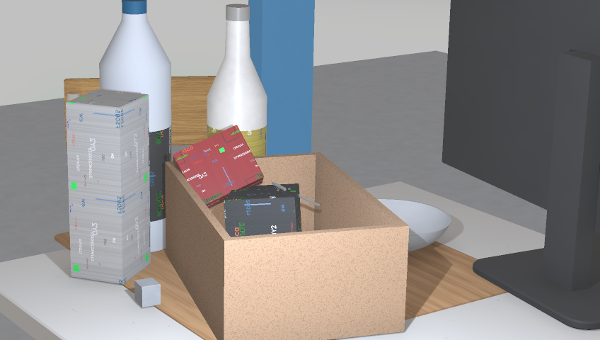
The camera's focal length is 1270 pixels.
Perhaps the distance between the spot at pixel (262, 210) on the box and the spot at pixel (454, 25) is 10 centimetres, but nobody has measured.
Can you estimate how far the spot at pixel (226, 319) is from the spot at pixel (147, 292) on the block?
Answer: Around 15 centimetres.
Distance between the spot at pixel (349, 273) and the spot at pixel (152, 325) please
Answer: Around 22 centimetres.
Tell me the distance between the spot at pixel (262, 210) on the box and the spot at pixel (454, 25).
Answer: Around 42 centimetres.
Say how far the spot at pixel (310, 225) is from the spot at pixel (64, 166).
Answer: Around 372 centimetres.
